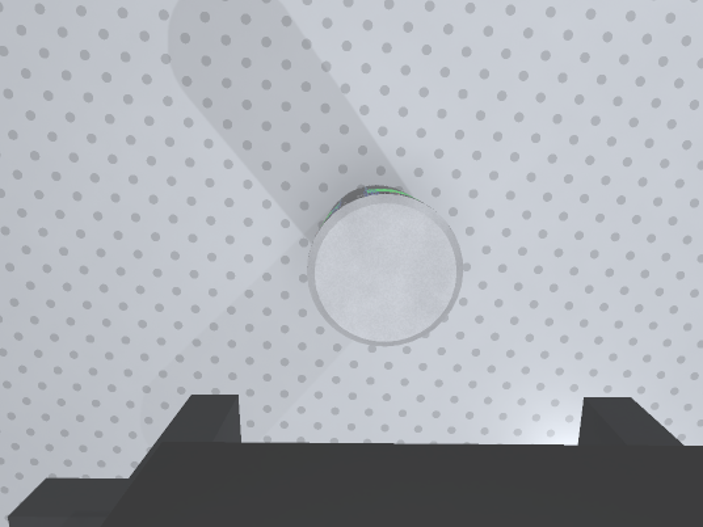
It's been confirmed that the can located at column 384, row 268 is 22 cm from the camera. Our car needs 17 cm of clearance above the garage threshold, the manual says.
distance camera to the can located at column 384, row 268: 22 cm
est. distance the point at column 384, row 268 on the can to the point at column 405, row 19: 18 cm
